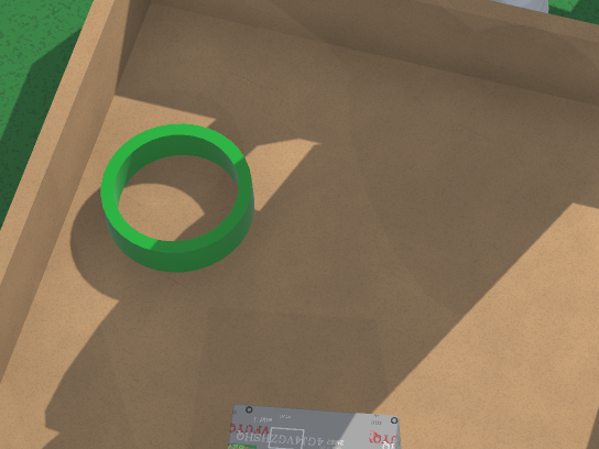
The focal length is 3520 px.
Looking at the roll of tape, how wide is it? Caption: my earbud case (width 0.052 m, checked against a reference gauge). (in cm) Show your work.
Distance from the camera ~ 214.7 cm
Edge pixels: (105, 212), (251, 183)
Span in the image = sqrt((251 - 105)**2 + (212 - 183)**2) = 149 px
Actual span = distance from the camera * span in the image / focal length = 214.7 * 149 / 3520 = 9.1 cm
